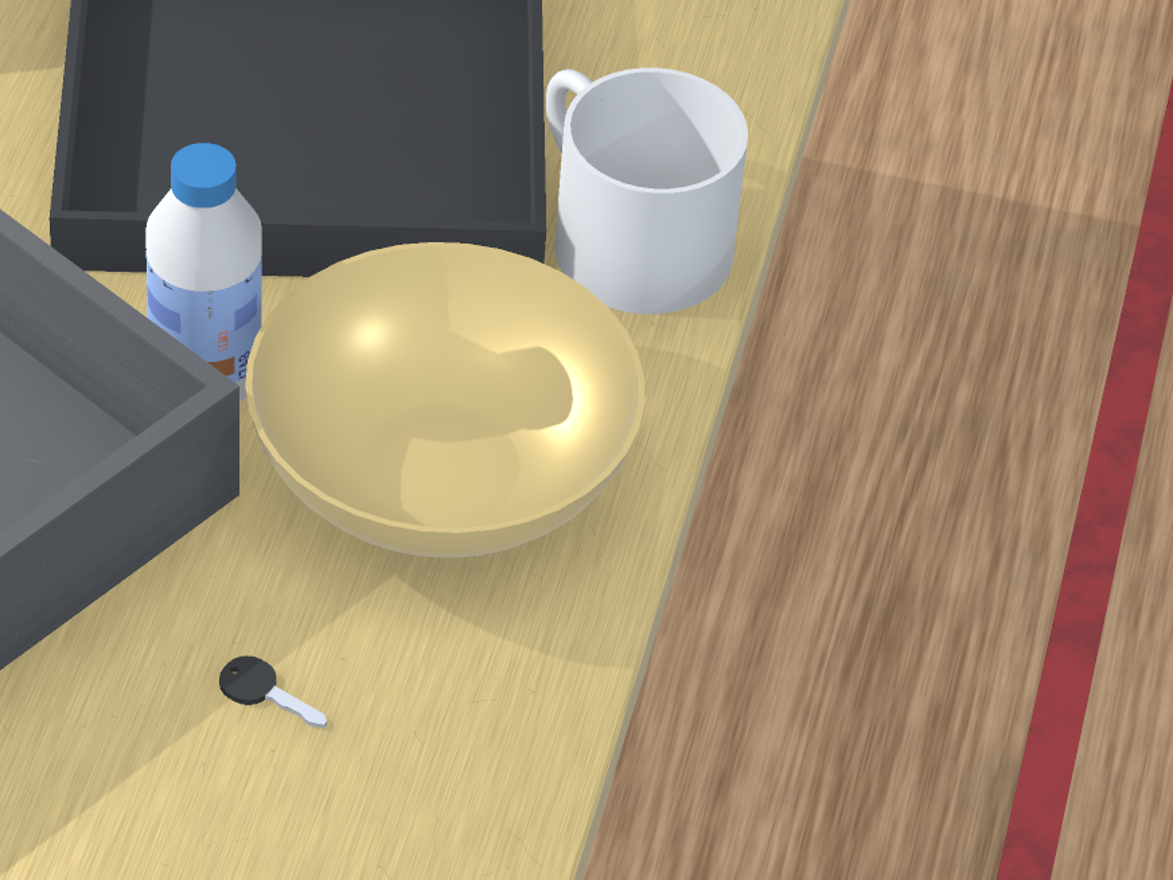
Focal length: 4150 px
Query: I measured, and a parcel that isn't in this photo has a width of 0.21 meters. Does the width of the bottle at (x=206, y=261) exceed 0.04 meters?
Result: Yep
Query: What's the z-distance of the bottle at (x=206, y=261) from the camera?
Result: The z-distance from the camera to the bottle at (x=206, y=261) is 1.92 meters.
